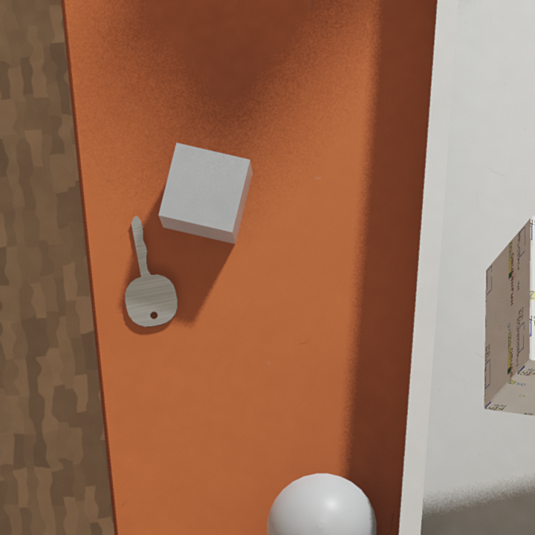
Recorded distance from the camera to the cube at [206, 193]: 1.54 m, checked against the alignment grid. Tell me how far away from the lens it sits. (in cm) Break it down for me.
Depth ~ 154.0 cm (your figure)
There's nothing to calculate: the depth is 154.0 cm.
